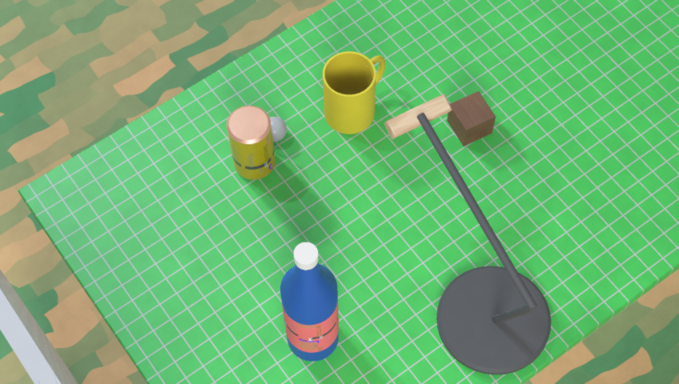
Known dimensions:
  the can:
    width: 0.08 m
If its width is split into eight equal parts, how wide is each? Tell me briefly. That comes to 0.01 m.
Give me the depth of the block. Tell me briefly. The block has a depth from the camera of 2.24 m.
